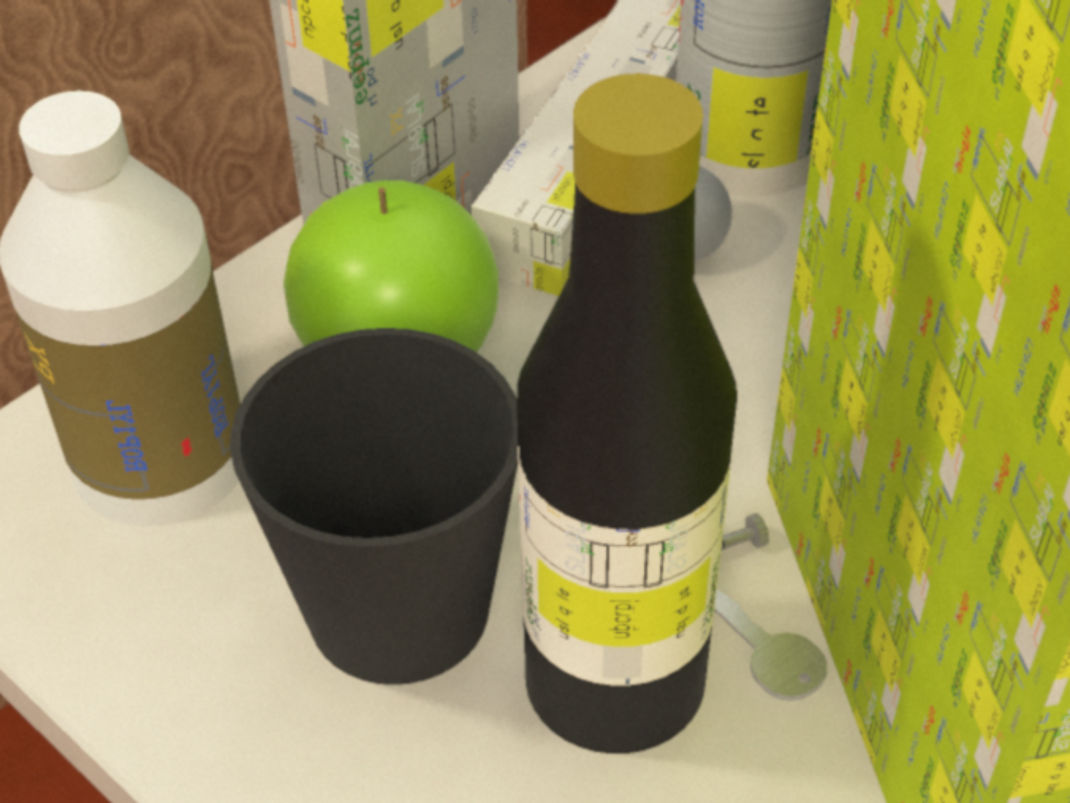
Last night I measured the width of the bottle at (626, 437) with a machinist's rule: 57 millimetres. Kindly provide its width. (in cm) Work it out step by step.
Actual size ≈ 5.7 cm (from the question)
There's nothing to calculate: the width is 5.7 cm.
